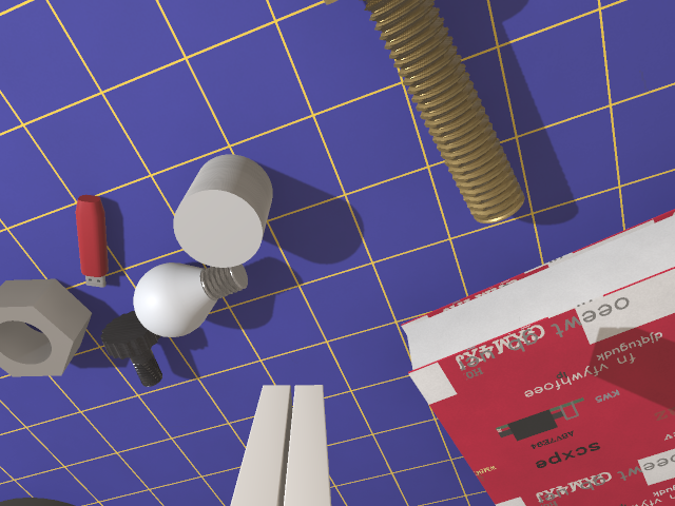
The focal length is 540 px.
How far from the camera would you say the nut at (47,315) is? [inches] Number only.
8.8

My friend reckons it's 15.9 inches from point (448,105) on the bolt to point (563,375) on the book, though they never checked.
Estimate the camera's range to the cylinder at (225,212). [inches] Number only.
7.2

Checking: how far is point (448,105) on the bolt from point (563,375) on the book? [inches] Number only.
4.9

